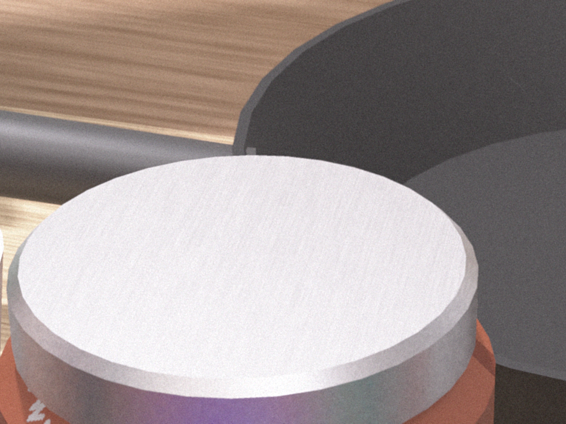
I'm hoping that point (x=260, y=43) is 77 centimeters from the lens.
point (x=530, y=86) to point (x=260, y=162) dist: 27 centimeters.
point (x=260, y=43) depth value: 70 centimeters.
